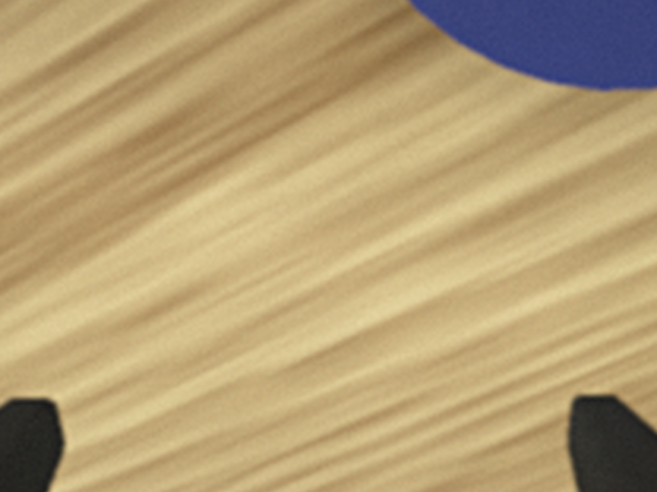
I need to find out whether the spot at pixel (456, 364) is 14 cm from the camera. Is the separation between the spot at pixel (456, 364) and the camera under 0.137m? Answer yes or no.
no
